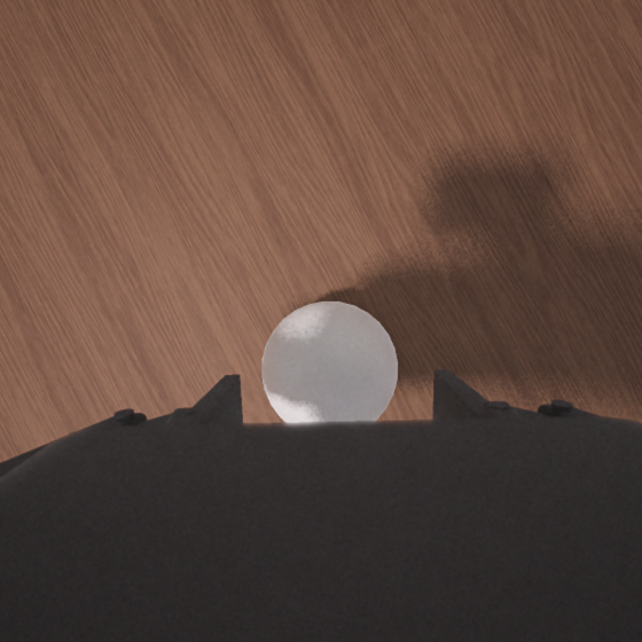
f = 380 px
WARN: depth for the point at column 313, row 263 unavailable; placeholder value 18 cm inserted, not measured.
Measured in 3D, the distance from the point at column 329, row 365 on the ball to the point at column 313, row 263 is 8.4 cm.
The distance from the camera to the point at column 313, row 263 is 22.1 cm.
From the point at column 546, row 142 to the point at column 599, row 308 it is 10.1 cm.
